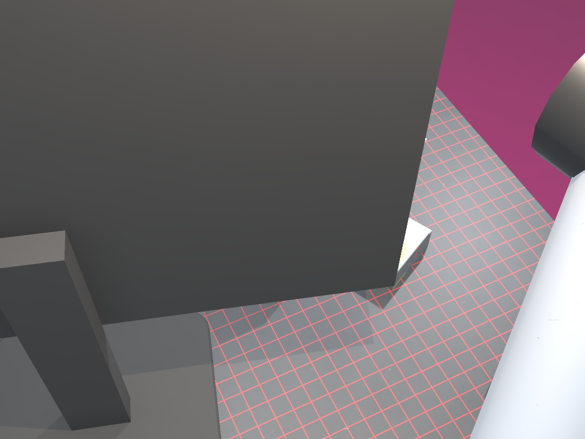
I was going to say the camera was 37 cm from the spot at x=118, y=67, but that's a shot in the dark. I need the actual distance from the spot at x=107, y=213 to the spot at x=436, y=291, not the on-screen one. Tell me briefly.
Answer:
Somewhere around 42 cm.
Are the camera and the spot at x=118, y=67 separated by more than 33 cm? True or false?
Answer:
true
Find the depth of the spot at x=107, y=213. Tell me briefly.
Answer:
51 cm, roughly.
